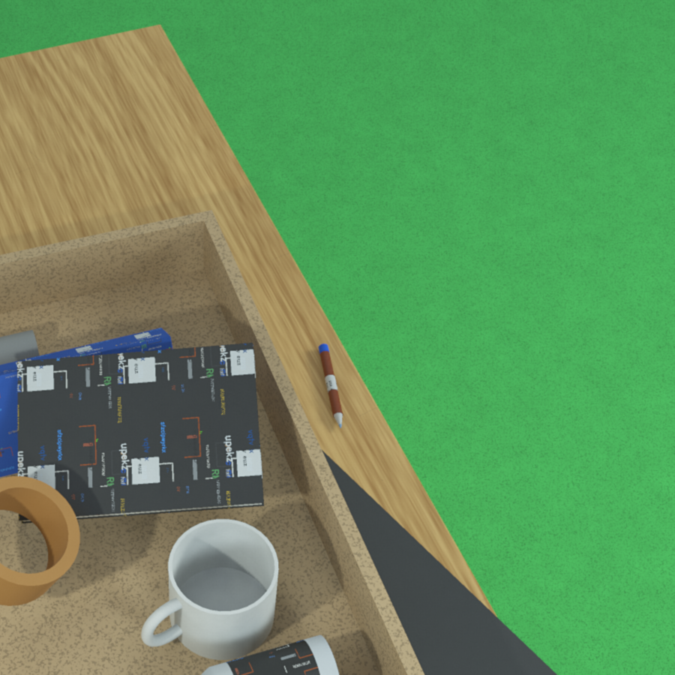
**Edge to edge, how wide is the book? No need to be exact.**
I'd say 15 centimeters.

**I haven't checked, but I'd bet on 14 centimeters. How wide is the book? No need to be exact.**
That'd be about 15 centimeters.

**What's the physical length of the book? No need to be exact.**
My estimate is 21 centimeters.

